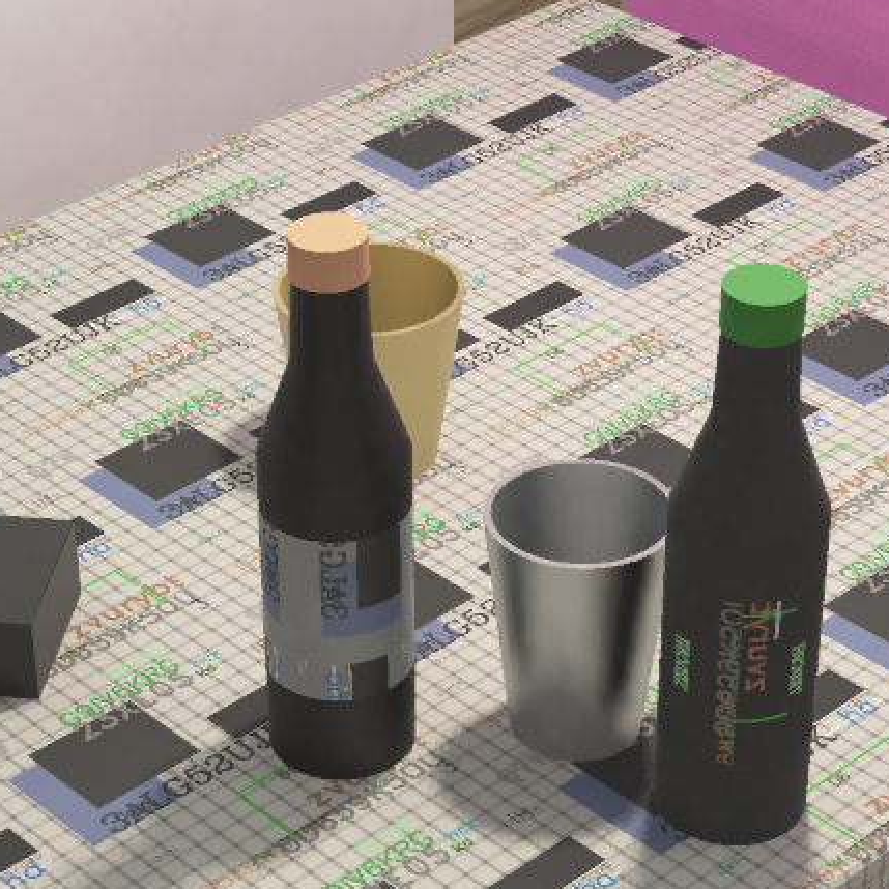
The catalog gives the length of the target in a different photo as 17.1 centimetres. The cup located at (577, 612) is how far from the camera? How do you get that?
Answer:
Real size ≈ 12.1 cm
Edges: (561, 760), (578, 458)
Size in pixels = √((578 - 561)² + (760 - 458)²) = 302 px
Focal length ≈ 2880 px
Distance = focal length × real size / size in pixels = 2880 × 12.1 / 302 = 115.4 cm
